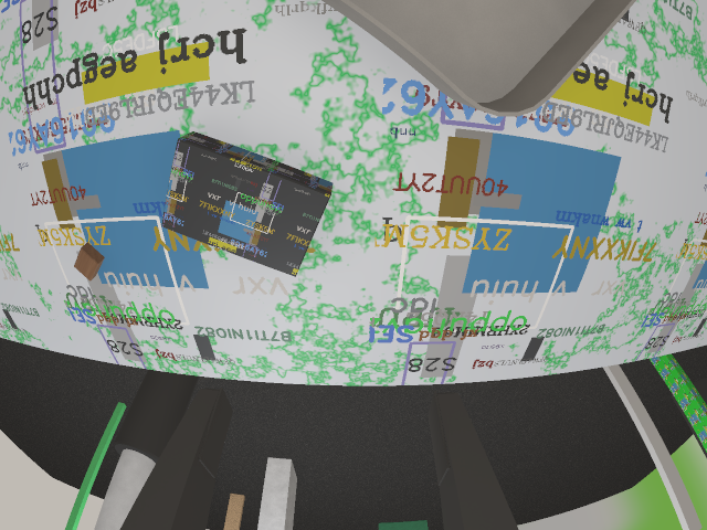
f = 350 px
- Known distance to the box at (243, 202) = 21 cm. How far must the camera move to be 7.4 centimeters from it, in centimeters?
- 13.6 centimeters
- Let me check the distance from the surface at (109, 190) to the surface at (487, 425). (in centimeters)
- 223 centimeters
